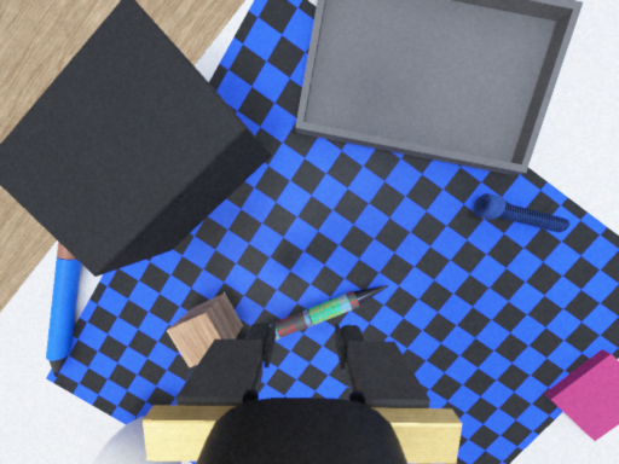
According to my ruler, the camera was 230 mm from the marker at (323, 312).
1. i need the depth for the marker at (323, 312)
The camera is 230 mm from the marker at (323, 312).
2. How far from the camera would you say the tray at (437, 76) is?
That's 206 mm.
